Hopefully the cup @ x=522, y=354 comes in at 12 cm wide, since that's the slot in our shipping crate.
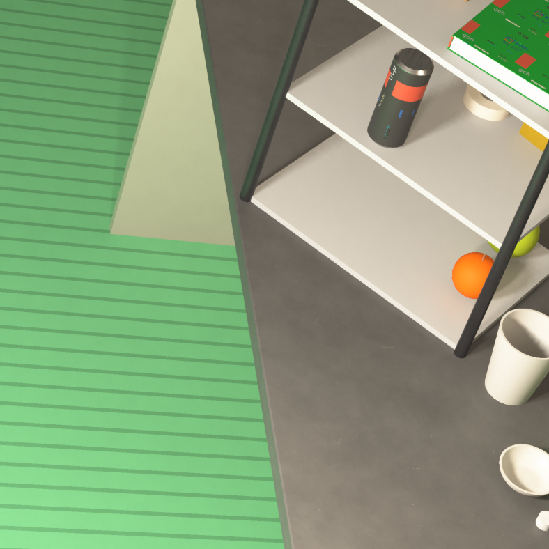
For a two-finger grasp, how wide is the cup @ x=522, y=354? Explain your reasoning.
Depth: about 282.1 cm
Endpoints: (496, 339), (545, 375)
Apparent span = sqrt((545 - 496)^2 + (375 - 339)^2) = 61 px
Focal length: about 2170 px
Actual span = depth * apparent span / focal length = 282.1 * 61 / 2170 = 7.9 cm
